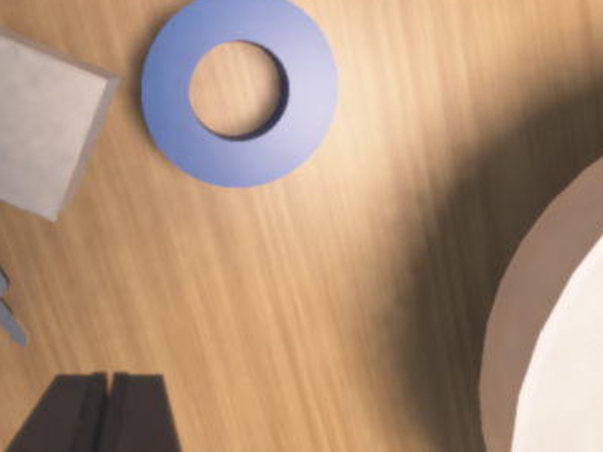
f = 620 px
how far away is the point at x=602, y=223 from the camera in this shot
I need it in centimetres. 16.5 centimeters
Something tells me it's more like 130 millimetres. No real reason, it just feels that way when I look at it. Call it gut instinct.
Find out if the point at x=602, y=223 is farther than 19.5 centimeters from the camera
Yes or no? no
